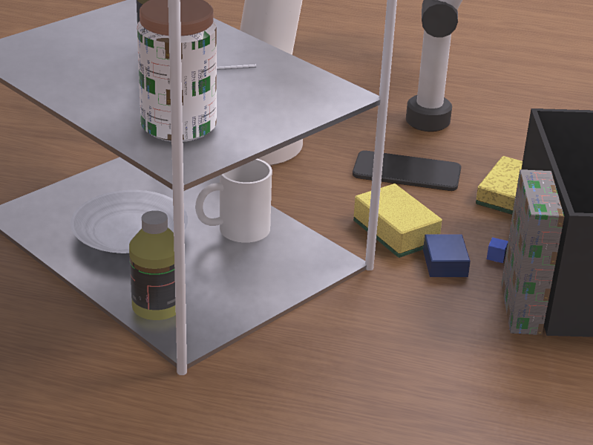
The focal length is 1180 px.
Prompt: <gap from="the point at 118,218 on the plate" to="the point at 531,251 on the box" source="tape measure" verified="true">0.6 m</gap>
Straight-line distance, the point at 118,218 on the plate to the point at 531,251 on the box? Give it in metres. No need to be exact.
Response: 0.6

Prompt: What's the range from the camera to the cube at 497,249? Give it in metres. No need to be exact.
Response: 1.7

